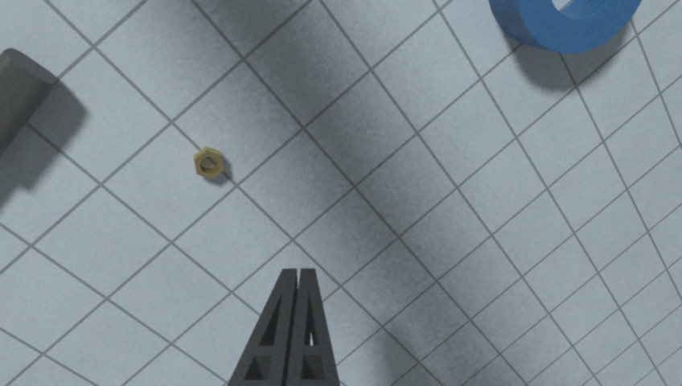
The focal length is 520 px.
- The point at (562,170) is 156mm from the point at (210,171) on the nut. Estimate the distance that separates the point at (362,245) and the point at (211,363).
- around 82mm
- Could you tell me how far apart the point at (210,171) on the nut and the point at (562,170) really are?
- 156mm
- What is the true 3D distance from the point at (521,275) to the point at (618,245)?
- around 57mm
